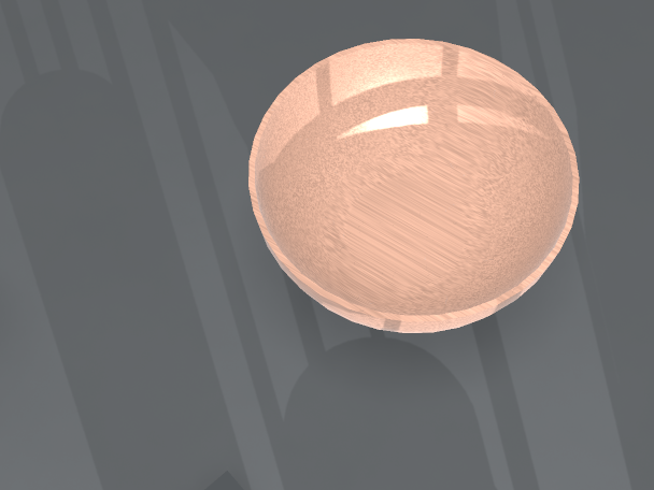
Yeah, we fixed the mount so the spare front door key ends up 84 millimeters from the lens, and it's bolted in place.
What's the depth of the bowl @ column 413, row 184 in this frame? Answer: 564 millimeters.
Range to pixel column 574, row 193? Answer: 488 millimeters.
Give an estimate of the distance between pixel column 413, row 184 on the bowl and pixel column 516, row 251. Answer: 73 millimeters.
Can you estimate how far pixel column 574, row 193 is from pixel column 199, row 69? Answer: 240 millimeters.
